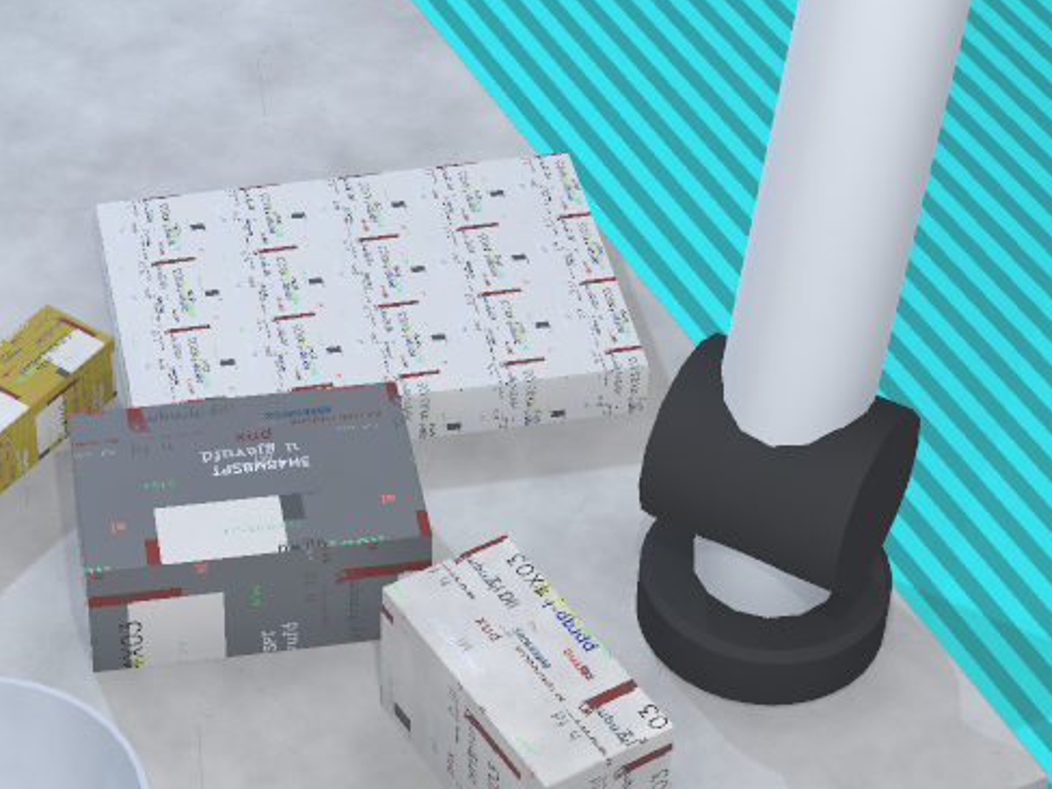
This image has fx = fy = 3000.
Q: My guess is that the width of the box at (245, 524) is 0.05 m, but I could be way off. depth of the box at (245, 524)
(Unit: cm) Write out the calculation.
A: Physical span ≈ 15.1 cm
Endpoints: (78, 543), (424, 505)
Span in the image = sqrt((424 - 78)^2 + (543 - 505)^2) = 348 px
Distance from the camera = focal length * physical span / span in the image = 3000 * 15.1 / 348 = 130.2 cm
